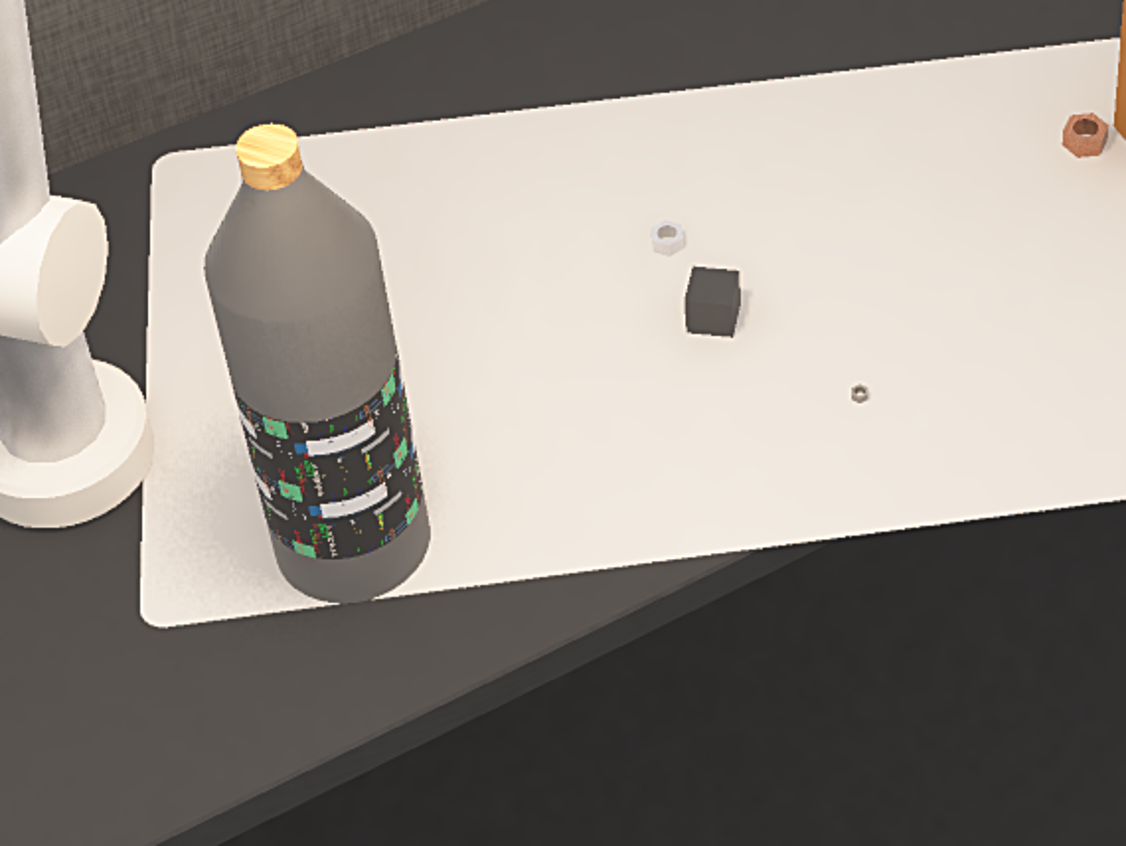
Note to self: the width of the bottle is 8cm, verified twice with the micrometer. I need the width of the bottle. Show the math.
Physical size = 8.0 cm, as given
So the width is 8.0 cm.
